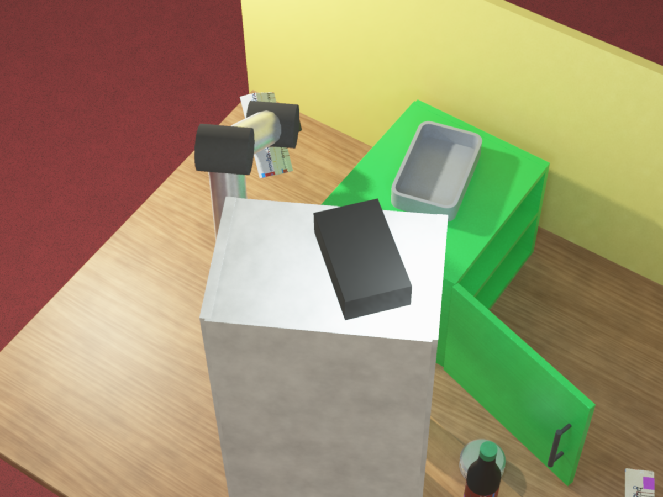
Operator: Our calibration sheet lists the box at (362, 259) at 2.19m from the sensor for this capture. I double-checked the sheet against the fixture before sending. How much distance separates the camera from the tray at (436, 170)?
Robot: 3.19m
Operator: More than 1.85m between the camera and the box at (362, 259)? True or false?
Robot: True
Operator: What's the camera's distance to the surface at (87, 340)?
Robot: 3.34m
